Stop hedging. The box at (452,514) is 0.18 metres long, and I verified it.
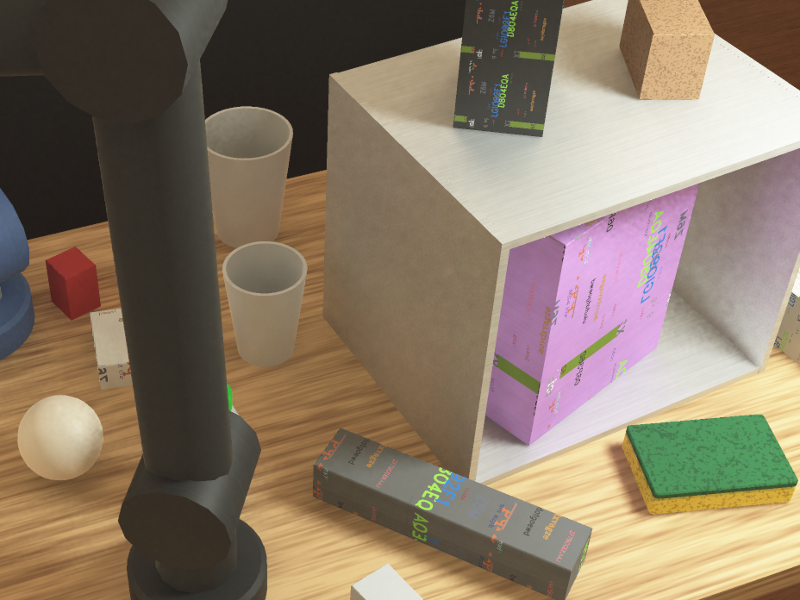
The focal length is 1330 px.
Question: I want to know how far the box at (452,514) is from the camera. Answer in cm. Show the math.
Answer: Actual size ≈ 18.0 cm (your figure)
Endpoints: (320, 457), (580, 566)
Size in pixels = √((580 − 320)² + (566 − 457)²) = 282 px
Depth = focal length × actual size / size in pixels = 1330 × 18.0 / 282 = 84.9 cm
